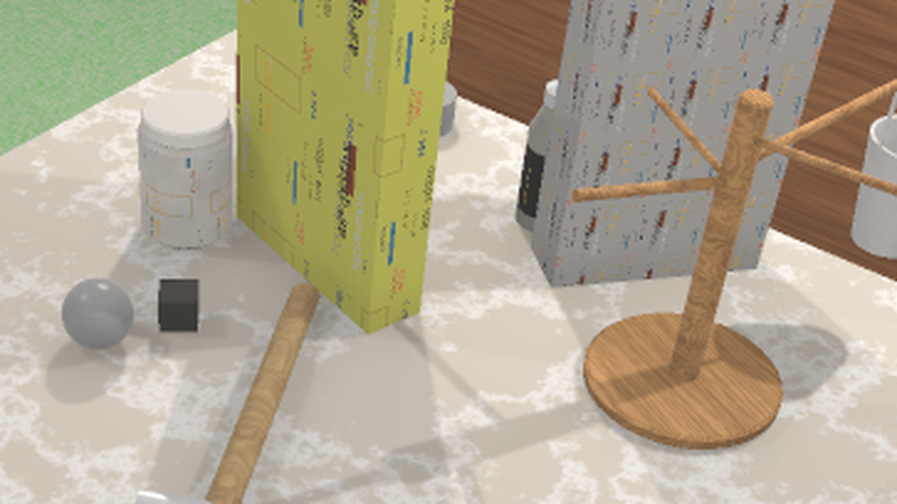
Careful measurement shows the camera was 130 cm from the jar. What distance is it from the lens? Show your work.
Depth = 130.0 cm (your figure)
Answer: 130.0 cm
